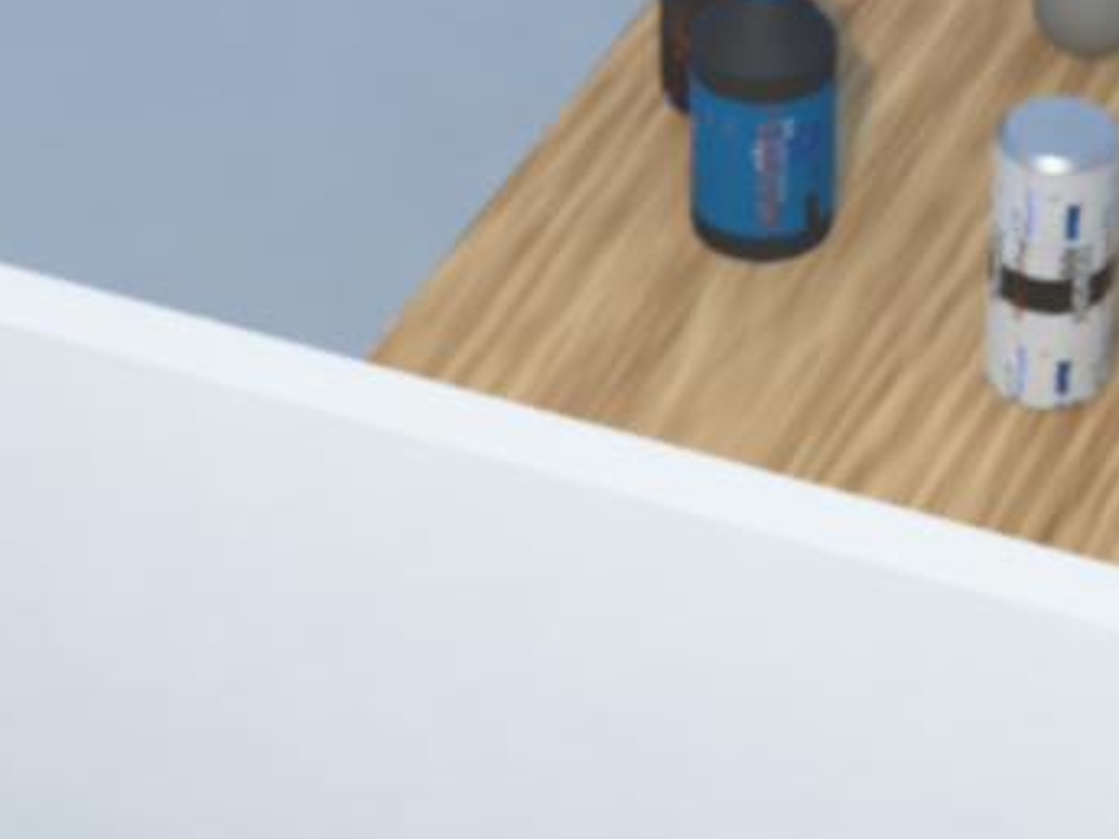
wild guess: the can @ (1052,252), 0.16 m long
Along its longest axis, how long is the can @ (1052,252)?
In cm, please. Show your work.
Distance from the camera ≈ 158.0 cm
Opposite edges: (1045, 408), (1060, 97)
Size in pixels = √((1060 − 1045)² + (408 − 97)²) = 311 px
Focal length ≈ 3760 px
True size = distance from the camera × size in pixels / focal length = 158.0 × 311 / 3760 = 13.1 cm
